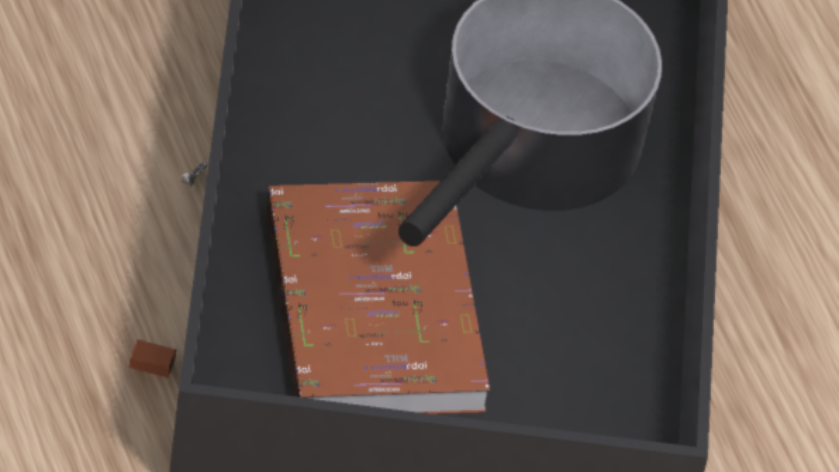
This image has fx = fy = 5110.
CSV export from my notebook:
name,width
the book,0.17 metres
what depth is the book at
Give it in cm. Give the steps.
Actual size = 17.0 cm (given)
Edges: (281, 313), (469, 285)
Apparent size = sqrt((469 - 281)^2 + (313 - 285)^2) = 190 px
Distance = focal length * actual size / apparent size = 5110 * 17.0 / 190 = 457.2 cm
